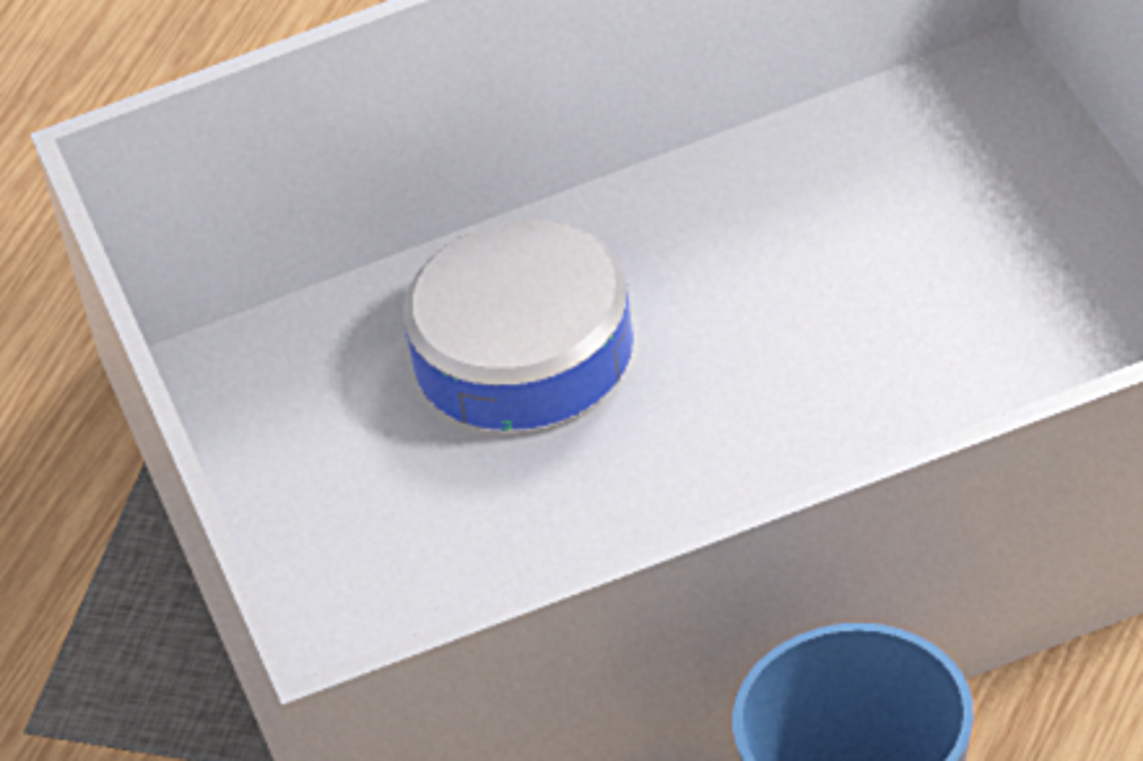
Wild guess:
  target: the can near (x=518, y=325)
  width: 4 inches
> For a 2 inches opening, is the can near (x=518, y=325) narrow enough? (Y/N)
N
